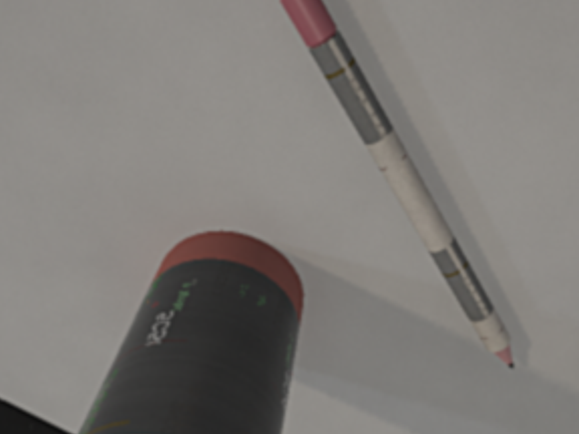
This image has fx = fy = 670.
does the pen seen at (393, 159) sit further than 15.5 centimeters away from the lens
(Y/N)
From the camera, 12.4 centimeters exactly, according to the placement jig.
N.
